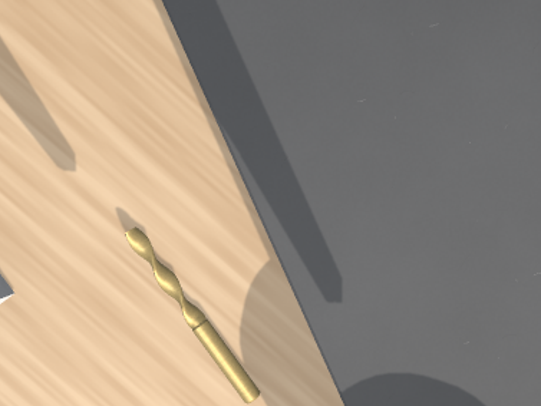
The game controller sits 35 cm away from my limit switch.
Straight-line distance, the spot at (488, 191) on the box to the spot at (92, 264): 11.7 cm.
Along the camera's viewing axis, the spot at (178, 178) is 18.7 cm out.
